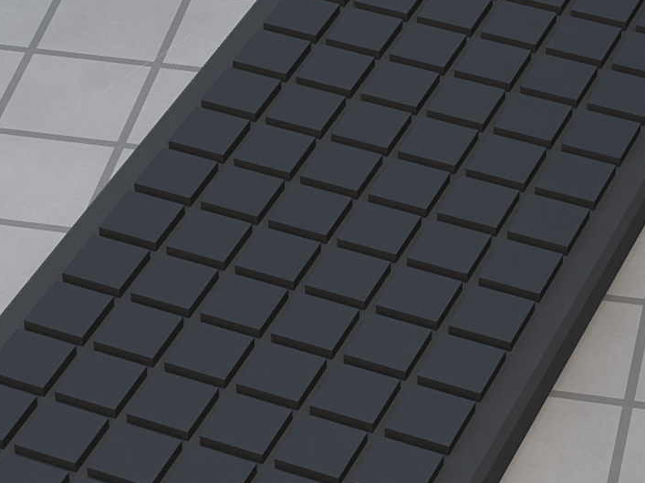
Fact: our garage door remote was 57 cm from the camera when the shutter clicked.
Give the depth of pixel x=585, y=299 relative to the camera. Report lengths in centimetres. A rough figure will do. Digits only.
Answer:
65
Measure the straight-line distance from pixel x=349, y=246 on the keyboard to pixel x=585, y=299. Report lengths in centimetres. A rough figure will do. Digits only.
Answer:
6
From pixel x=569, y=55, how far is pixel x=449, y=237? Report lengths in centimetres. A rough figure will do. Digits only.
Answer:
8
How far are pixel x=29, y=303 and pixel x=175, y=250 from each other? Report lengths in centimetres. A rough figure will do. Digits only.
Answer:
4
